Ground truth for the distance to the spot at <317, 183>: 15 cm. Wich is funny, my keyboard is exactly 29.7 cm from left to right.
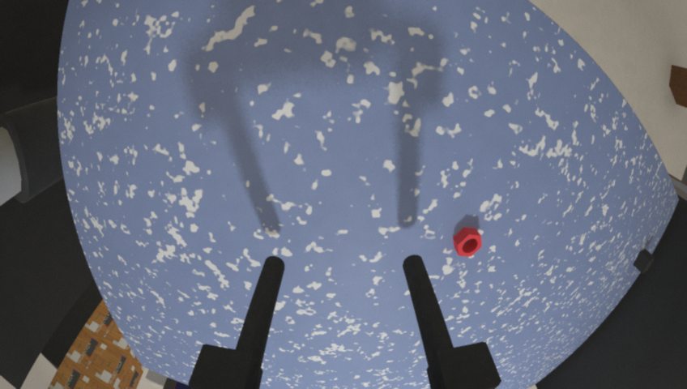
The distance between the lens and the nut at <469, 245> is 17.1 cm.
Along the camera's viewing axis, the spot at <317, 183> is 15 cm out.
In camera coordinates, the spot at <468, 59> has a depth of 12 cm.
